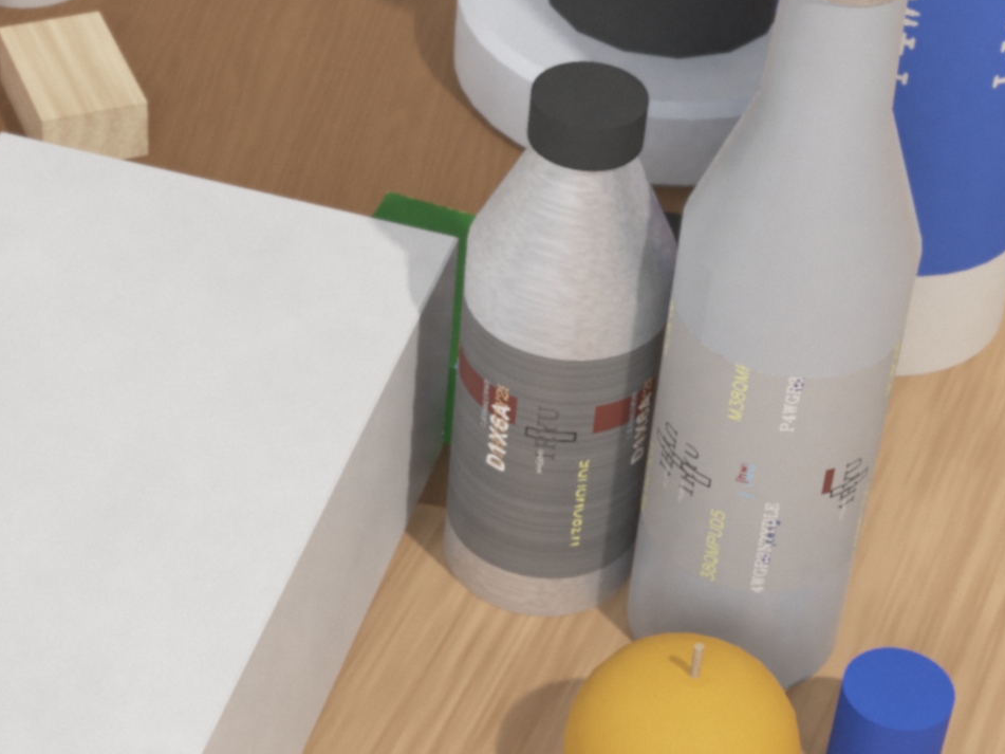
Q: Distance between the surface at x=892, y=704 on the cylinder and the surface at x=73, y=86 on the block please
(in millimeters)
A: ~365 mm
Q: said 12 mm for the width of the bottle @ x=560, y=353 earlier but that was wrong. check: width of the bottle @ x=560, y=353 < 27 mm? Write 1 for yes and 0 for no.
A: 0
